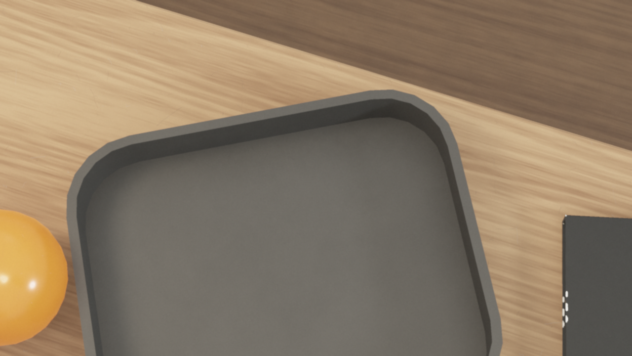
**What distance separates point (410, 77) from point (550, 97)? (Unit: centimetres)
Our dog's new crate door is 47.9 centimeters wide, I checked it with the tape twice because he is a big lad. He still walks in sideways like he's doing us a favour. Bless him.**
19 centimeters

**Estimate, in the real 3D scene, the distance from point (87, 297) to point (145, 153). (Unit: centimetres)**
9.9 centimeters

